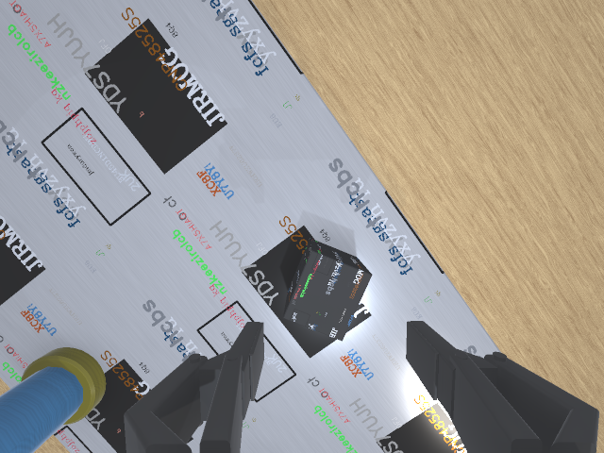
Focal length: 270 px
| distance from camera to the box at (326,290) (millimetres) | 244 |
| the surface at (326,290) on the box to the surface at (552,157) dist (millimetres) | 1331 |
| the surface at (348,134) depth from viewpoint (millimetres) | 1069 |
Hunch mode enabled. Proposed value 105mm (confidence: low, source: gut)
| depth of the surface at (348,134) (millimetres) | 1069 |
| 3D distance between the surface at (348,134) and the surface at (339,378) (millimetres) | 936 |
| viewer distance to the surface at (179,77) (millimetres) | 293 |
